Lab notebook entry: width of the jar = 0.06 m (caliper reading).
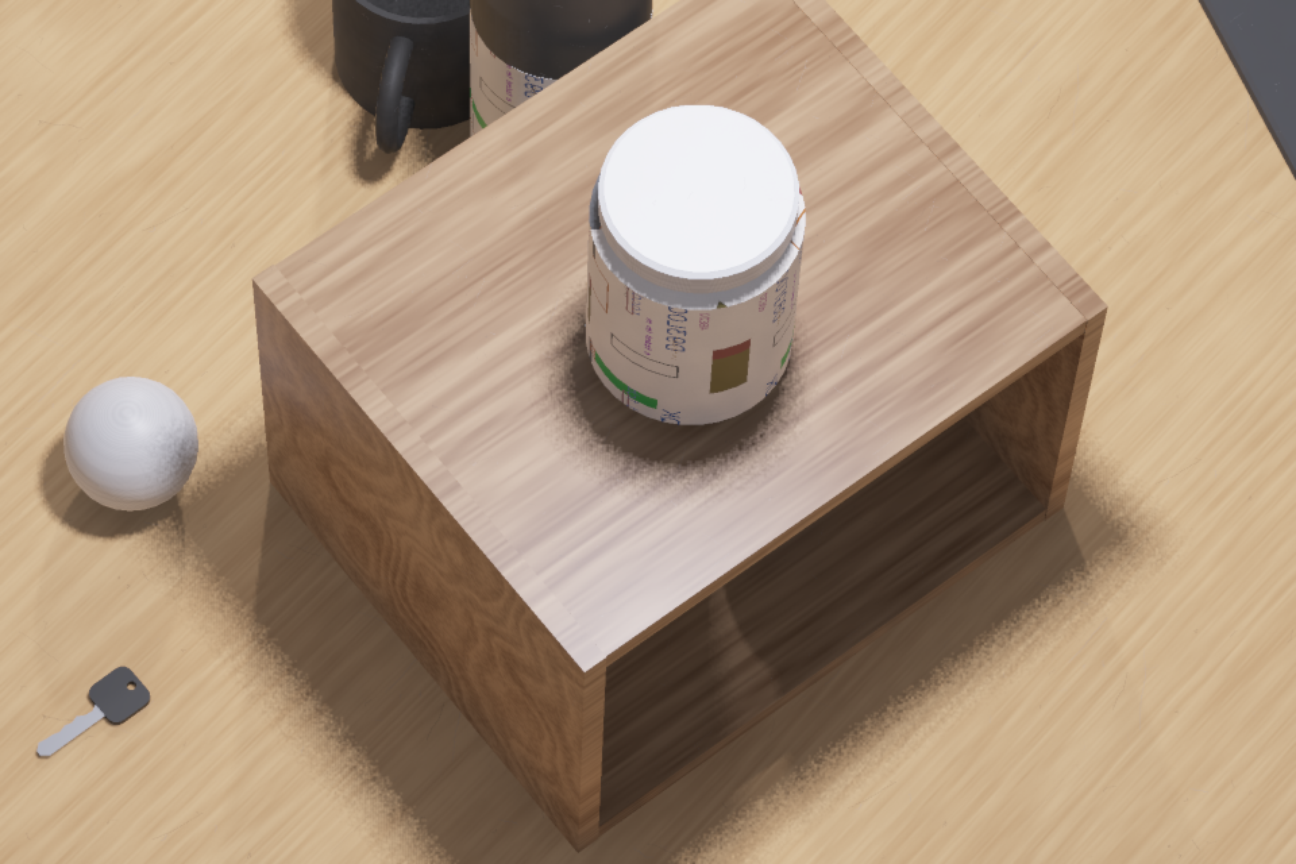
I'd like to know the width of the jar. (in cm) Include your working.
Physical size = 6.0 cm (as stated)
There's nothing to calculate: the width is 6.0 cm.
